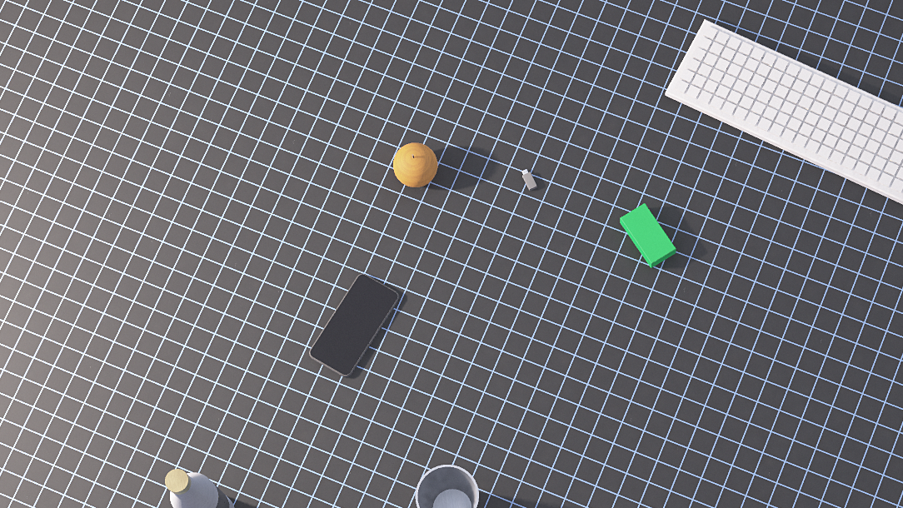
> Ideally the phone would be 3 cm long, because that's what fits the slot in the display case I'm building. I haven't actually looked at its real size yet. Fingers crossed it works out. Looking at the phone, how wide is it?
Approx. 7 cm
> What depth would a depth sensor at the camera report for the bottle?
Approx. 237 cm
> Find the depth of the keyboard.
Approx. 261 cm
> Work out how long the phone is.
Approx. 14 cm
